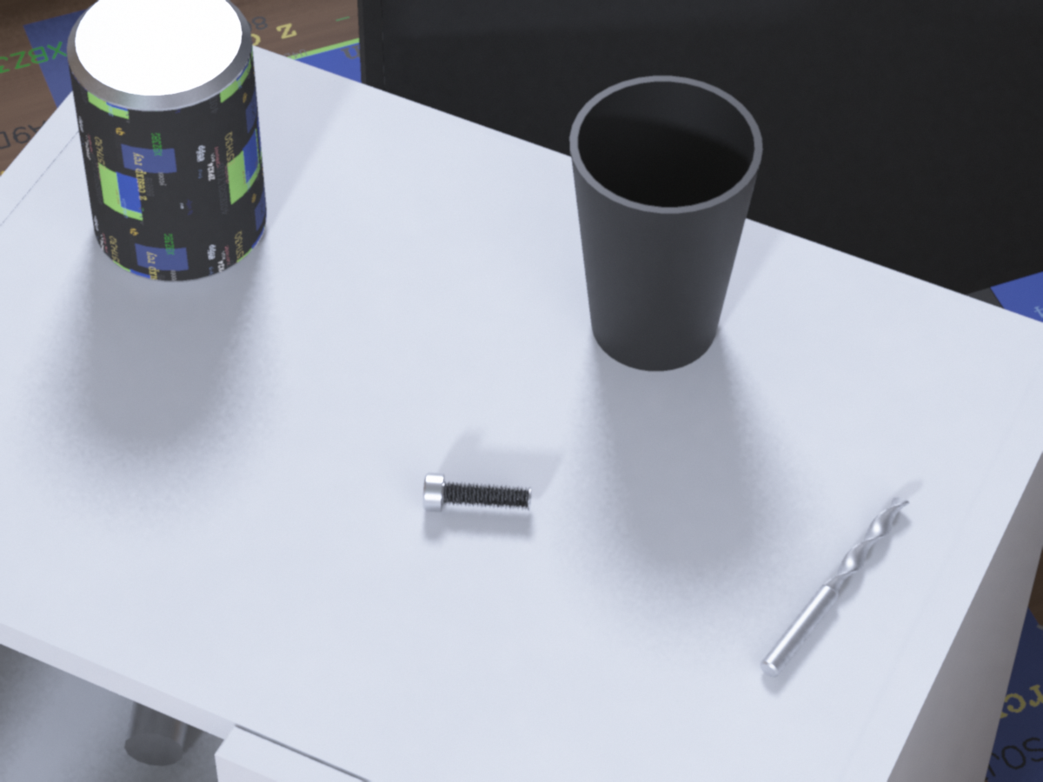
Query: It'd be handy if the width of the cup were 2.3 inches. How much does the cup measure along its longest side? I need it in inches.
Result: I make the cup about 4.8 inches.
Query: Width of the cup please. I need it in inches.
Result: My estimate is 2.6 inches.
